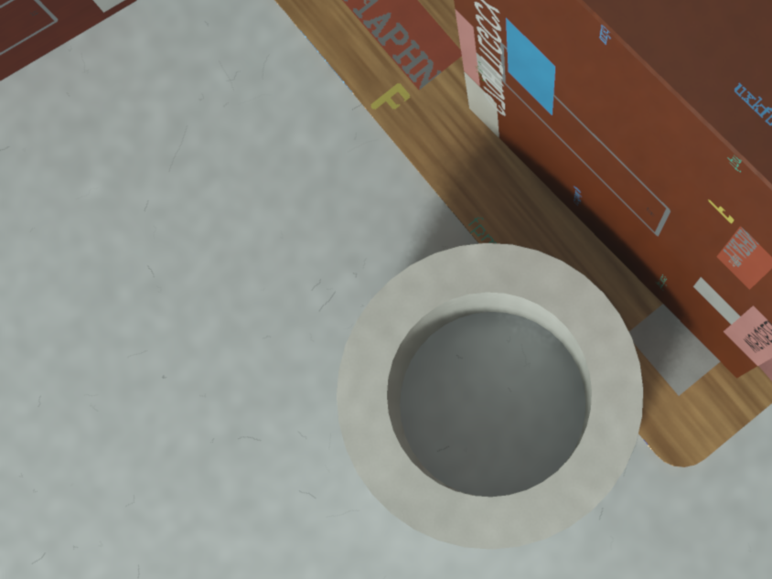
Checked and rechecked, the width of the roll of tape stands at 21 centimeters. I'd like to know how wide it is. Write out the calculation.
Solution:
True size = 21.0 cm (from the question)
Answer: 21.0 cm
